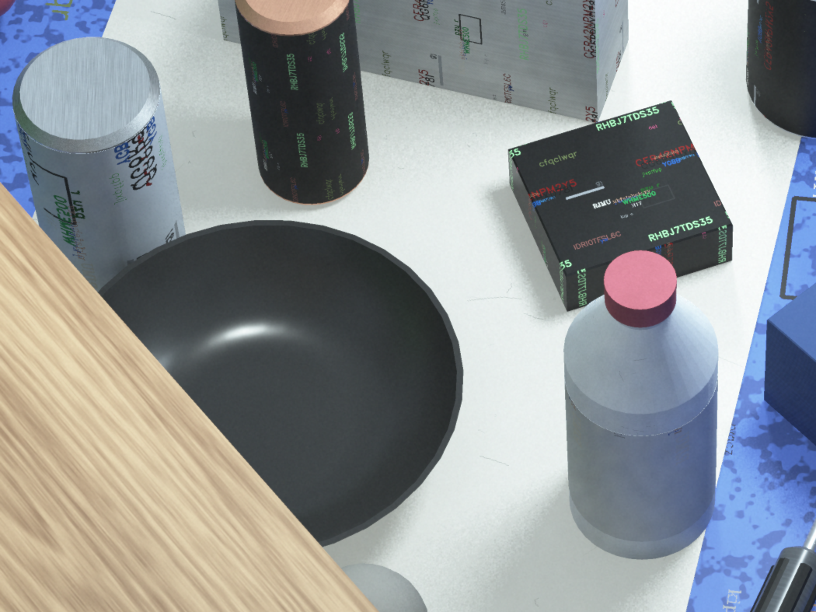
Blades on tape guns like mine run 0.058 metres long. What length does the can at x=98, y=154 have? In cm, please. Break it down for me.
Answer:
Distance from the camera: about 171.8 cm
Opposite edges: (73, 39), (124, 267)
Size in pixels = sqrt((124 - 73)^2 + (267 - 39)^2) = 234 px
Focal length: about 3790 px
True size = distance from the camera * size in pixels / focal length = 171.8 * 234 / 3790 = 10.6 cm
